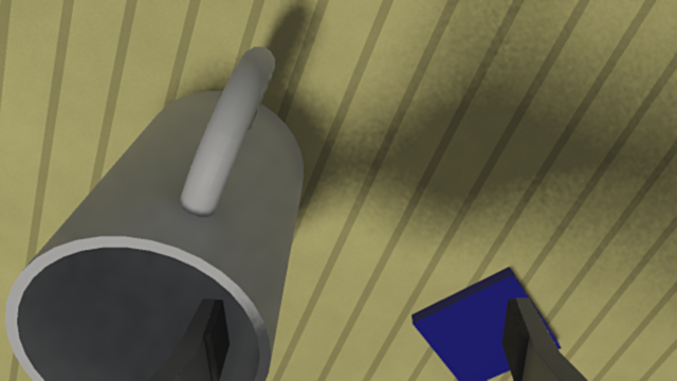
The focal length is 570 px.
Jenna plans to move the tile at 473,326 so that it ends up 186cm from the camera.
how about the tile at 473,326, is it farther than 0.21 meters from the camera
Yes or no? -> yes
